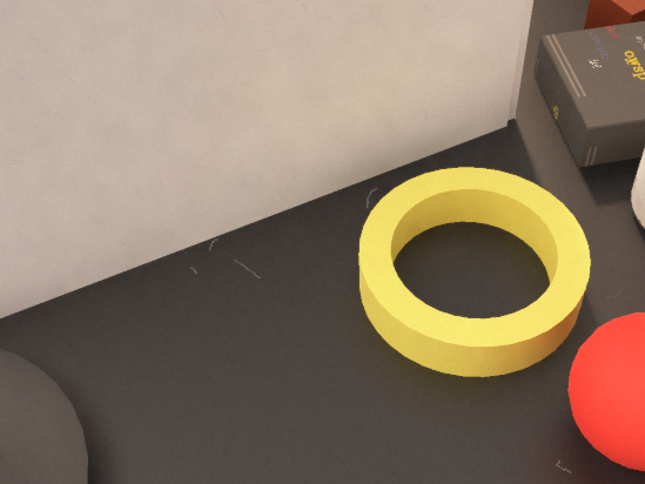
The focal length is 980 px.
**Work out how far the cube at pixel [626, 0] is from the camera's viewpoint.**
Approx. 543mm.

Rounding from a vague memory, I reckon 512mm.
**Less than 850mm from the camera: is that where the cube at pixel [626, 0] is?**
Yes.

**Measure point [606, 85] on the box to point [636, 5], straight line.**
Approx. 68mm.

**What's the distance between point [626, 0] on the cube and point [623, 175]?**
Approx. 110mm.

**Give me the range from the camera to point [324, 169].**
Approx. 487mm.

